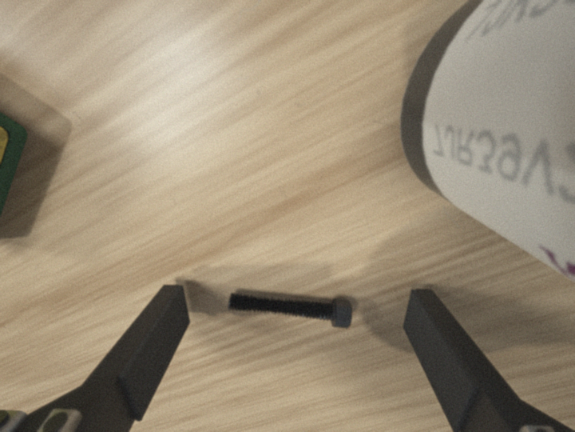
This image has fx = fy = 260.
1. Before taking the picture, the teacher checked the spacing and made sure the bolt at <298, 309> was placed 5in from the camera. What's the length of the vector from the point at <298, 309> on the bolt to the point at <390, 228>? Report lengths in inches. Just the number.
2.3
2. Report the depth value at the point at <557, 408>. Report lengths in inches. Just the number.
6.5
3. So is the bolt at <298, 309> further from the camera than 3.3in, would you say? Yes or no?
Yes.
